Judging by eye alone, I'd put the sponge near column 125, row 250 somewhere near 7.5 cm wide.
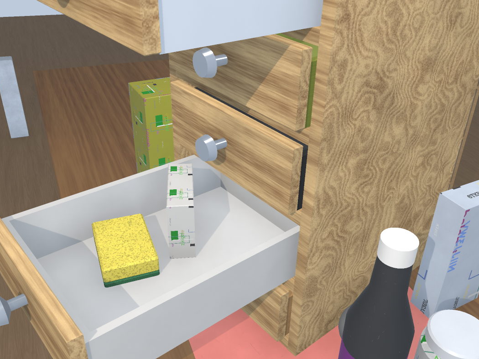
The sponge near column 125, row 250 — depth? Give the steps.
Actual span ≈ 5.6 cm
Opposite edges: (97, 255), (152, 243)
Apparent span = √((152 - 97)² + (255 - 243)²) = 56 px
Focal length ≈ 490 px
Depth = focal length × actual span / apparent span = 490 × 5.6 / 56 = 49.0 cm
